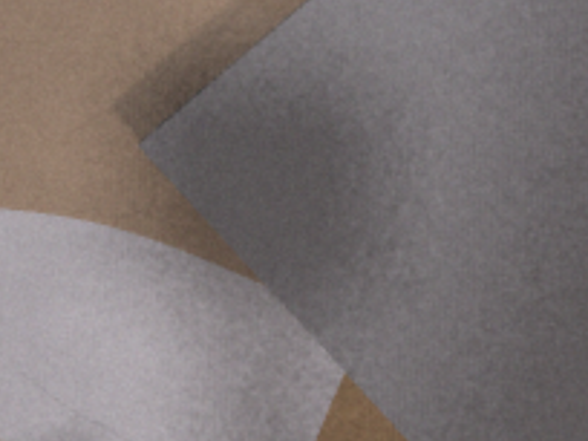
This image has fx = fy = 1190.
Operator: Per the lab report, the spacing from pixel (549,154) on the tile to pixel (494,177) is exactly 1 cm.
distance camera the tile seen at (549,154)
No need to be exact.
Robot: 20 cm
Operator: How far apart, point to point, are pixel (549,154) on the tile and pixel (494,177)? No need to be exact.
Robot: 1 cm
